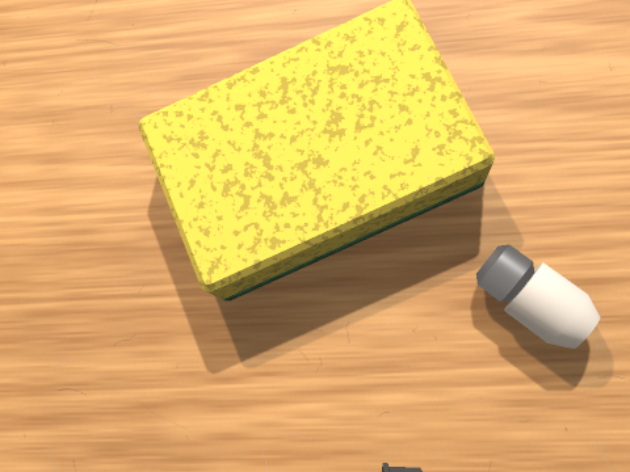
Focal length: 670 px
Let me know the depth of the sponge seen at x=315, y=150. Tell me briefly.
21.9 centimetres or so.
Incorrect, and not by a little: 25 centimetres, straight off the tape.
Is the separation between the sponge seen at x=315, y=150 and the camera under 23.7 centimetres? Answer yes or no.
No
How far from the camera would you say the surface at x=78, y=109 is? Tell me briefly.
The depth is 30.1 centimetres.
